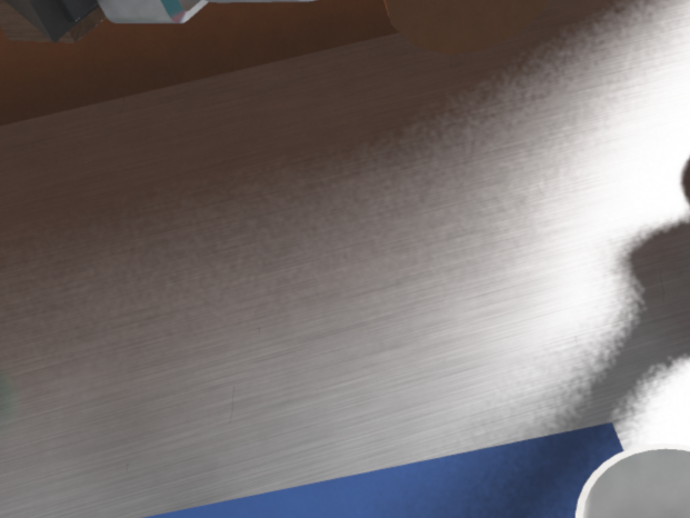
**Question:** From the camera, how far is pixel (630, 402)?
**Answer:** 764 mm

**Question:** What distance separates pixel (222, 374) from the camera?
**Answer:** 780 mm

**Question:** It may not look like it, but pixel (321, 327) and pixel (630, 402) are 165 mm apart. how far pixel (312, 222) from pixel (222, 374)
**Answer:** 115 mm

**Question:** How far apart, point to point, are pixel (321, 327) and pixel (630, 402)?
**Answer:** 165 mm

